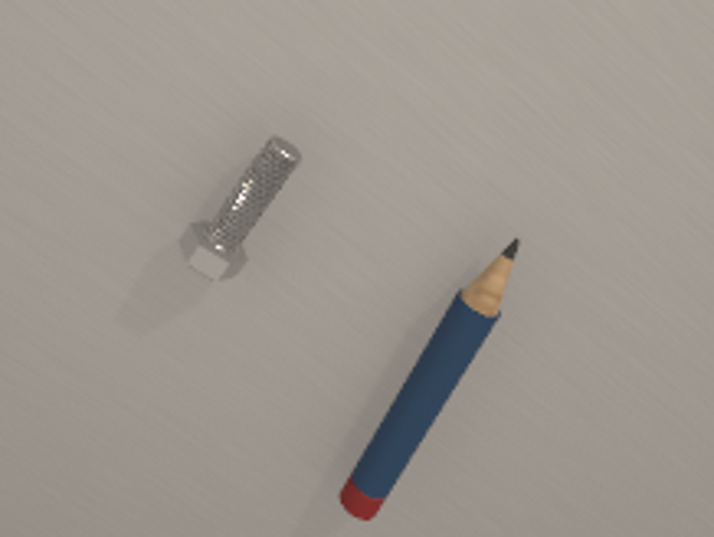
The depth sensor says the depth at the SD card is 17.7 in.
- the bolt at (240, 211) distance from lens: 8.6 in.
